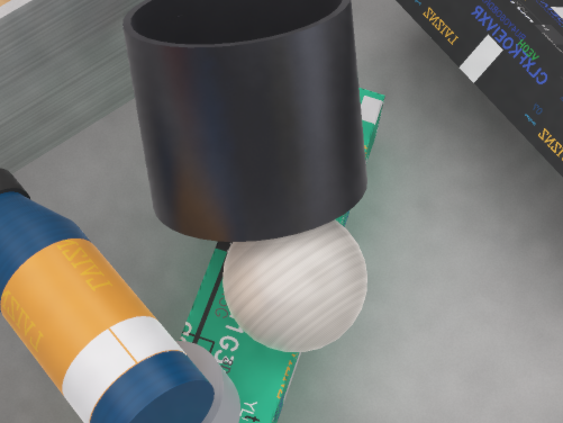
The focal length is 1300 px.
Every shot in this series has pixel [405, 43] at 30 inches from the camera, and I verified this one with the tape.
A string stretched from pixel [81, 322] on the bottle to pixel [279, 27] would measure 7 inches.
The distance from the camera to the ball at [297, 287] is 22.8 inches.
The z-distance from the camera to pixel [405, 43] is 30 inches.
